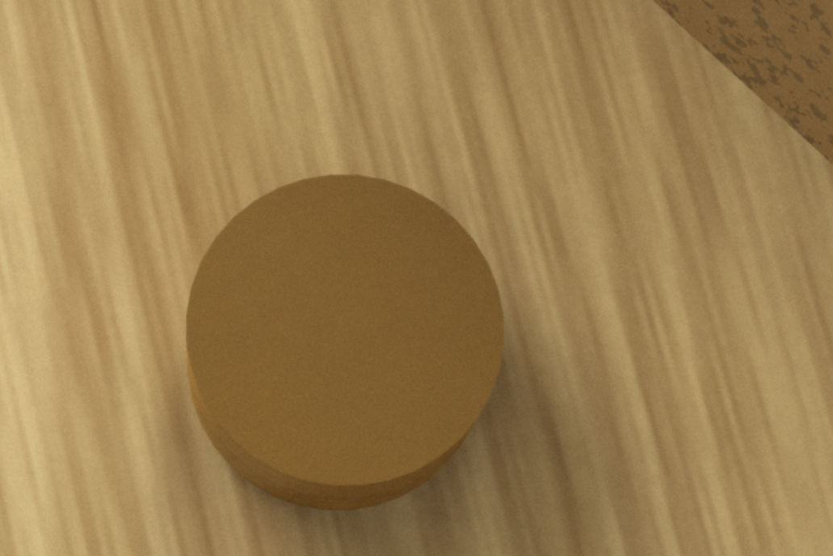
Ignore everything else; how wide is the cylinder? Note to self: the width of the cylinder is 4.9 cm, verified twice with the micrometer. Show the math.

Real size ≈ 4.9 cm (your figure)
No estimate is needed, so the answer is 4.9 cm.
